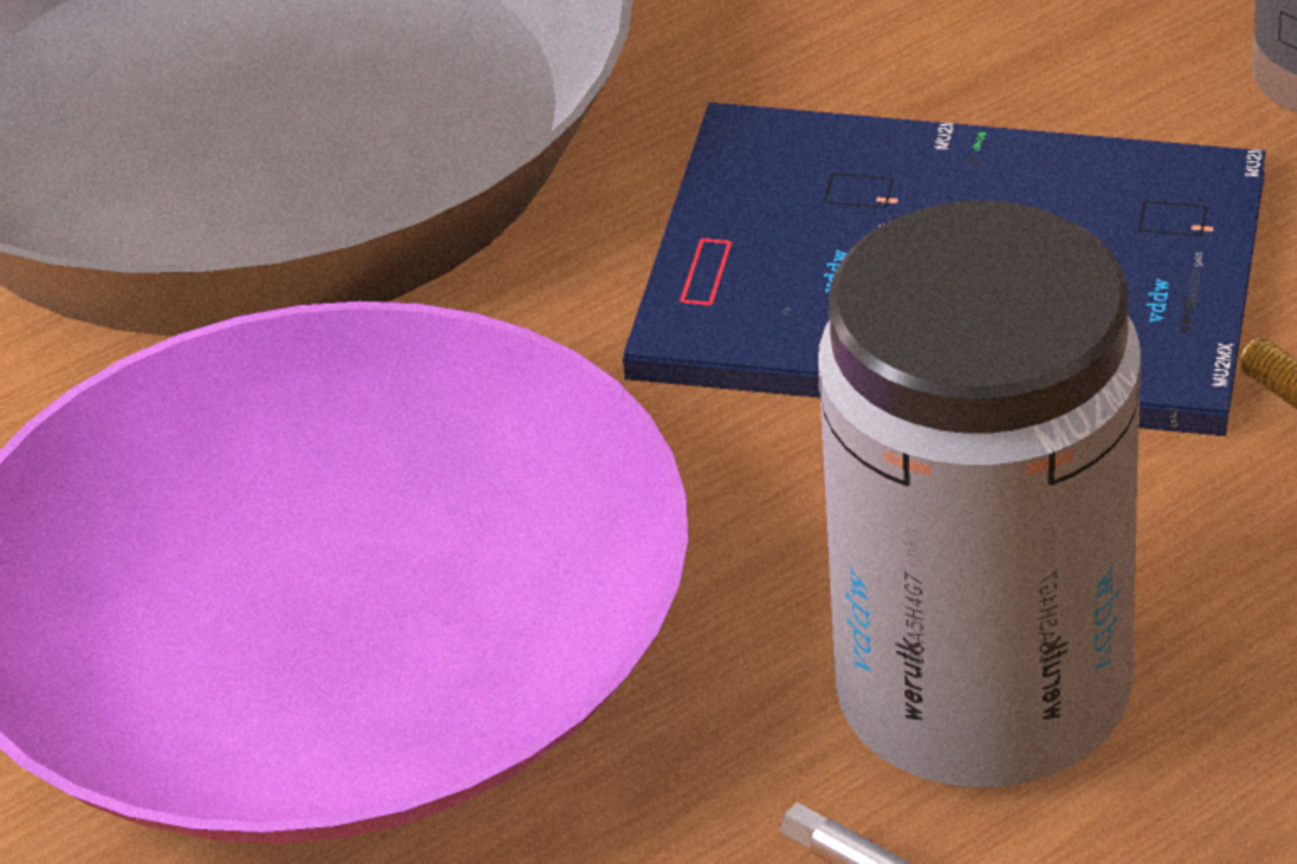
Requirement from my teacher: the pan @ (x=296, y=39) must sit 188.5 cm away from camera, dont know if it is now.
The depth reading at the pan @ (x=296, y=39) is 115.5 cm.
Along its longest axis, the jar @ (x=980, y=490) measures 14.9 cm.
